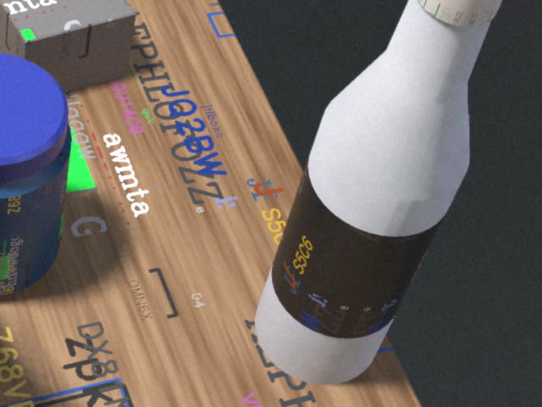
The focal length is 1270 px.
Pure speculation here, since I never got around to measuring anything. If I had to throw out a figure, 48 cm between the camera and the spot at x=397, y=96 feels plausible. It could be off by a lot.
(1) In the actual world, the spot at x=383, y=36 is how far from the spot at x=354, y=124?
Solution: 120.1 cm.
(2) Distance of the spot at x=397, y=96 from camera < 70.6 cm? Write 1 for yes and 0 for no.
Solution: 1
